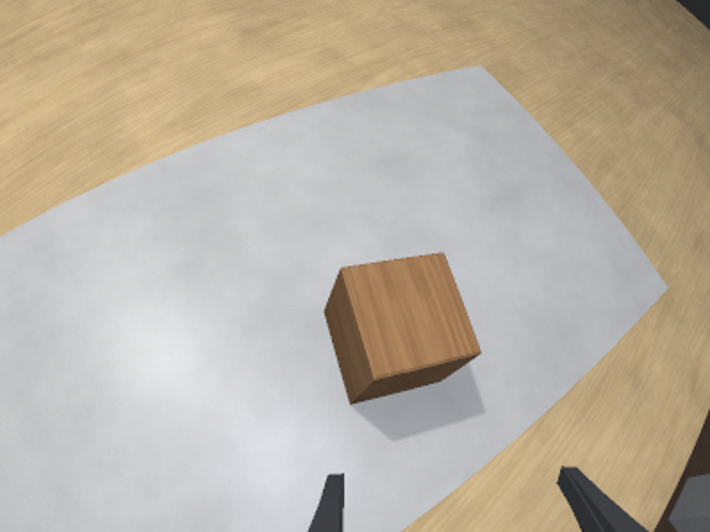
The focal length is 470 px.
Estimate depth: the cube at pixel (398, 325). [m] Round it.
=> 0.21
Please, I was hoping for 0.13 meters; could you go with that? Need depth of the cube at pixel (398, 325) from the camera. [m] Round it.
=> 0.21
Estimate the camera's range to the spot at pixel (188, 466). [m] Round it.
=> 0.21
